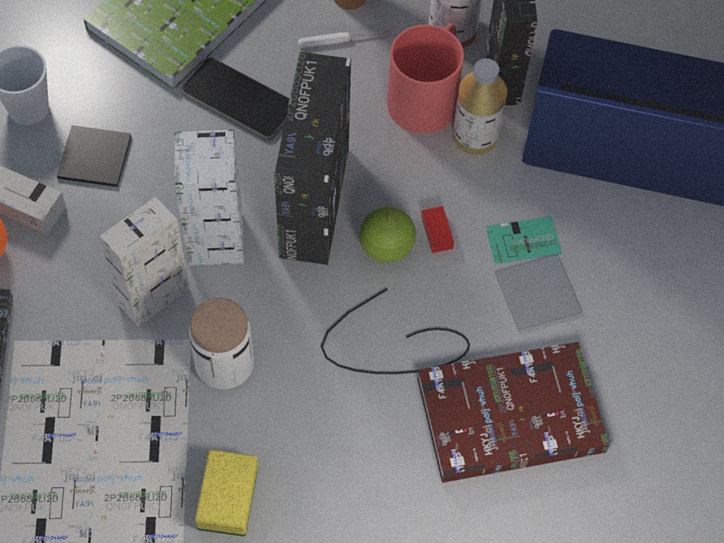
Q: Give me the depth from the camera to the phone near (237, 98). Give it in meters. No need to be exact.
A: 1.9
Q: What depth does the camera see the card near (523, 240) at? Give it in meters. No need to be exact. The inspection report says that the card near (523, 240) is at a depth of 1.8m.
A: 1.8
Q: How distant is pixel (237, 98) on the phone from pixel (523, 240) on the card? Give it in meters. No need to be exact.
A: 0.4
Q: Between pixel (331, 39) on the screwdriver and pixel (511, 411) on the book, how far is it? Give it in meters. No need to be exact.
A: 0.6
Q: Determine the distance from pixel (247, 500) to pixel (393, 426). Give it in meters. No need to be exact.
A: 0.2
